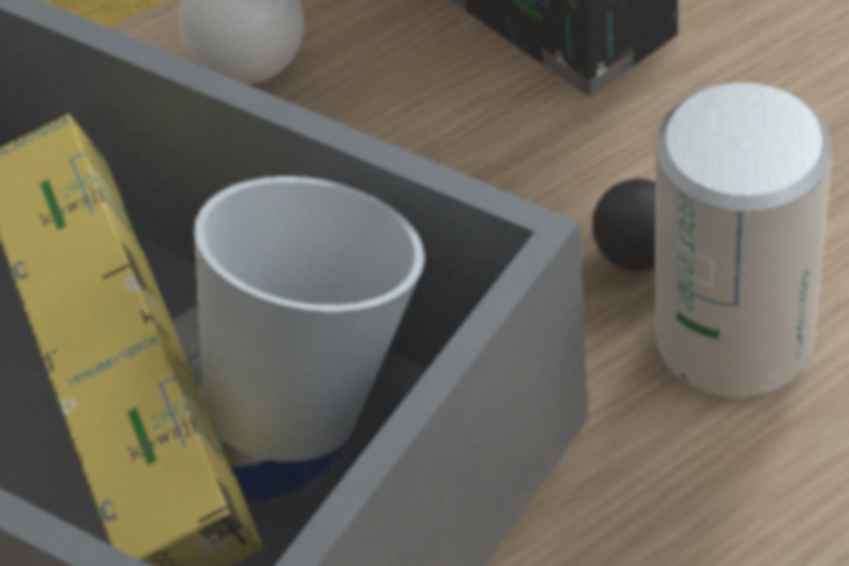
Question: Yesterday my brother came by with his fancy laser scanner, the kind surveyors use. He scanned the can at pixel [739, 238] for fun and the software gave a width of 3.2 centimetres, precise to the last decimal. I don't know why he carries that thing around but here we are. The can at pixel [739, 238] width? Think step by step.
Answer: Real size = 3.2 cm (as stated)
No estimate is needed, so the answer is 3.2 cm.
